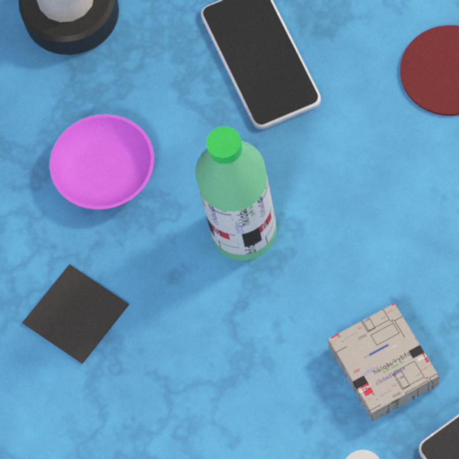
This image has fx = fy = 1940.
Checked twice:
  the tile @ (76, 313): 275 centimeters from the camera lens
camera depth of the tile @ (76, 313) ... 275 centimeters
